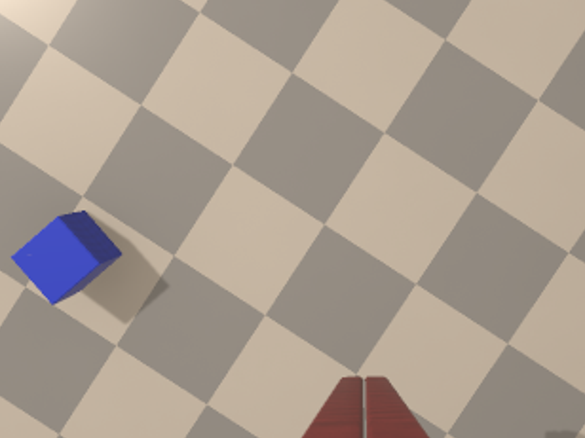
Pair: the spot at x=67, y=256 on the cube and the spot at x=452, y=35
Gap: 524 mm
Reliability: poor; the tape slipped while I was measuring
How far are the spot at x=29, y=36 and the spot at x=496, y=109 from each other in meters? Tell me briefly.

~0.183 m

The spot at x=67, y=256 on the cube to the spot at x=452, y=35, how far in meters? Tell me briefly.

Looks like 0.164 m.

